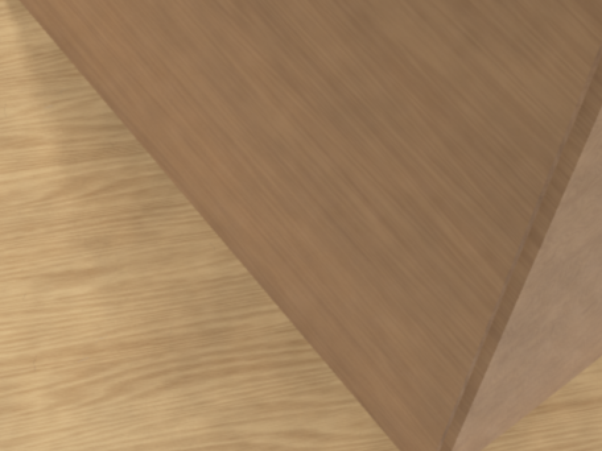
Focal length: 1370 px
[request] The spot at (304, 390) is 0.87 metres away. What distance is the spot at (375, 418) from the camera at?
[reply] 0.858 metres
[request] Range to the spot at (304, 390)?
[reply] 0.87 metres
